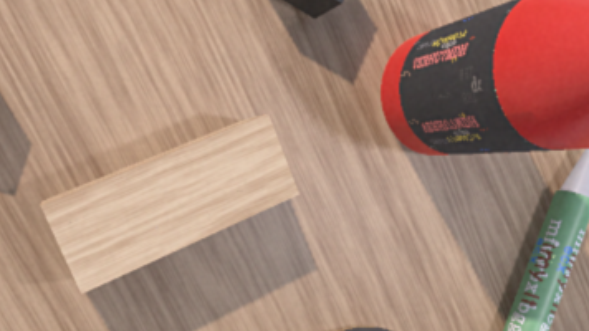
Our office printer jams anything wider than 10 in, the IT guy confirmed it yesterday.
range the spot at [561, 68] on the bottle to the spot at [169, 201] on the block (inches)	5
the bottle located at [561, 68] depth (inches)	7
